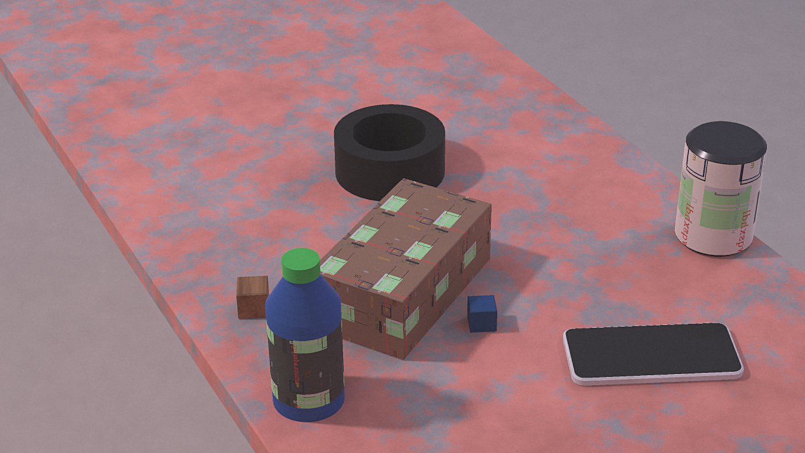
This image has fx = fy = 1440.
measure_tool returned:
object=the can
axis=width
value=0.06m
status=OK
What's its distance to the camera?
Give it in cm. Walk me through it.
Actual span = 6.0 cm, as given
Opposite edges: (680, 184), (759, 193)
Apparent span = √((759 - 680)² + (193 - 184)²) = 80 px
Distance from the camera = focal length · actual span / apparent span = 1440 · 6.0 / 80 = 108.0 cm
